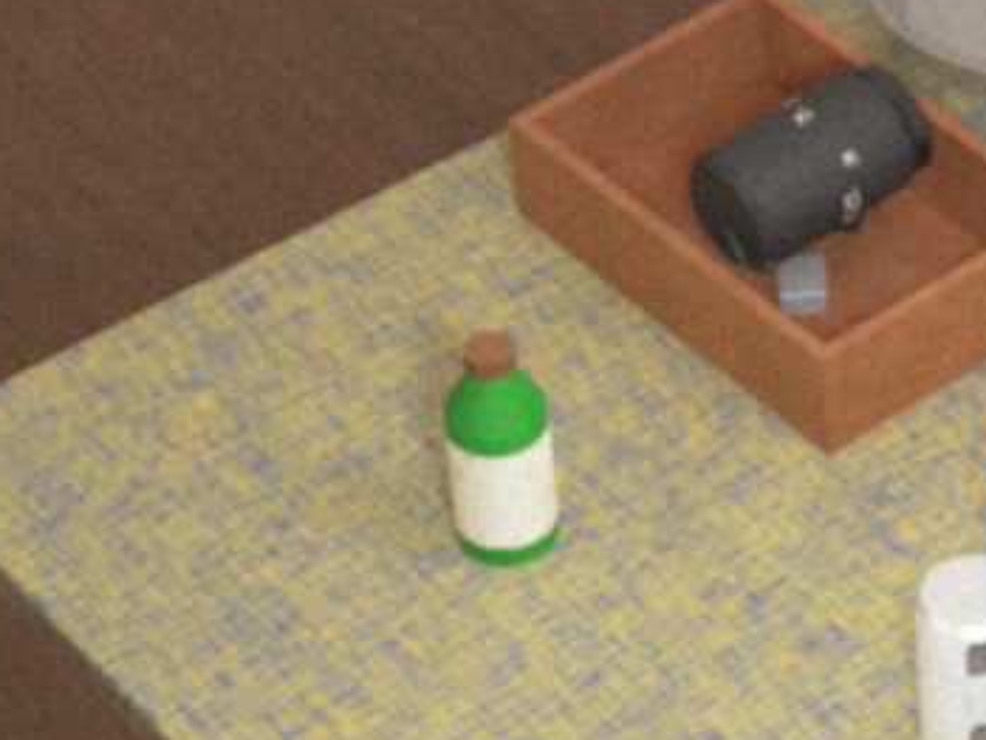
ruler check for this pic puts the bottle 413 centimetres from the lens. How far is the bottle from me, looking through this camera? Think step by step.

Distance from the camera = 413.0 cm (from the question)
There's nothing to calculate: the depth is 413.0 cm.
